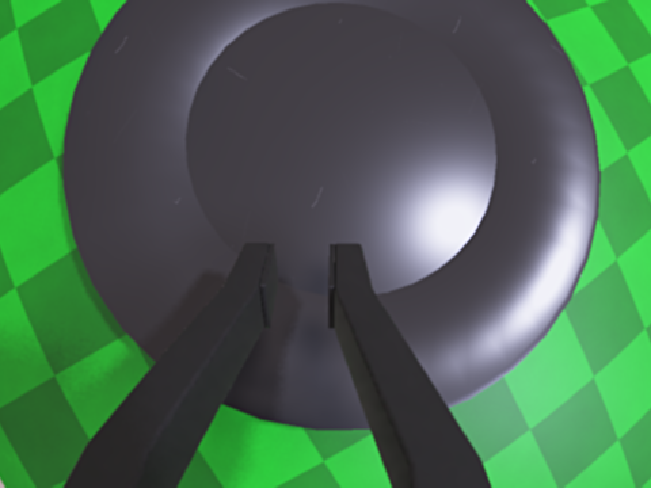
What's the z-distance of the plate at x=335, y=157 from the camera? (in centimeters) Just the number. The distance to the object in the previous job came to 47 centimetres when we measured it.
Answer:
17.4
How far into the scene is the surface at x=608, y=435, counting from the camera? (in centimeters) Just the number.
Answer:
17.6
